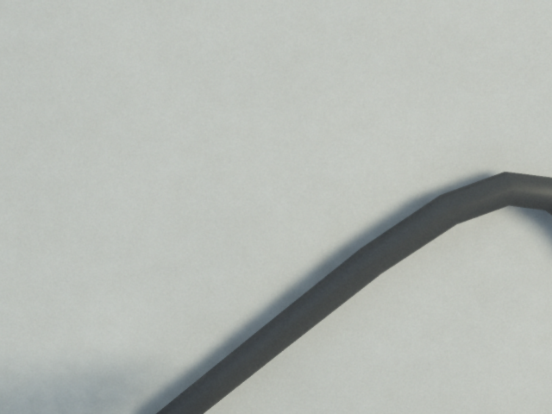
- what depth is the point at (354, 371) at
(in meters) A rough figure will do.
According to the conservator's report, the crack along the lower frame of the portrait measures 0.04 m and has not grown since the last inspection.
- The camera is 0.12 m from the point at (354, 371).
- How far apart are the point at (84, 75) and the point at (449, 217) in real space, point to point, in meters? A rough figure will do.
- About 0.08 m apart.
